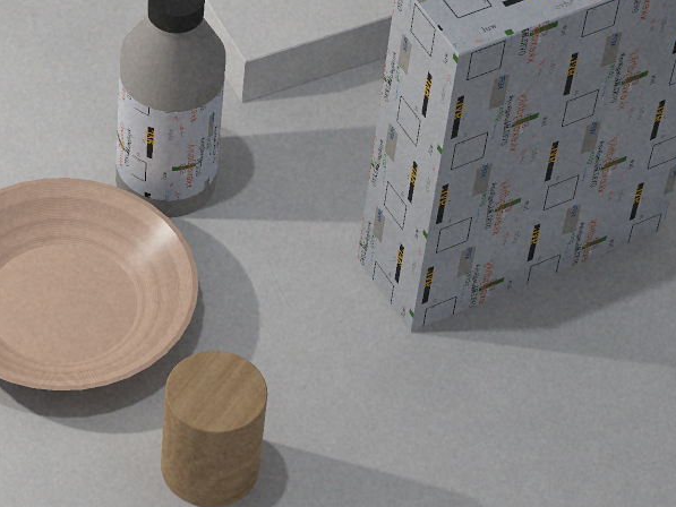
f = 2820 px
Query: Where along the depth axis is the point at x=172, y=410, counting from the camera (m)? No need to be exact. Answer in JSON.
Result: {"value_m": 1.4}
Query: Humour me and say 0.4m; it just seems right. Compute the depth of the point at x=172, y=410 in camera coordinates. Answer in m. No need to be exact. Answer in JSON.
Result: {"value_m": 1.4}
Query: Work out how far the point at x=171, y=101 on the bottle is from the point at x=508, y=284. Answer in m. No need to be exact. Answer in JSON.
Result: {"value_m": 0.2}
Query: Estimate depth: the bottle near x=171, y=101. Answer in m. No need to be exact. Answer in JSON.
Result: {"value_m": 1.5}
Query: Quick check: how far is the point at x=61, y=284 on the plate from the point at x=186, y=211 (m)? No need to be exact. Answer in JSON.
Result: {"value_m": 0.1}
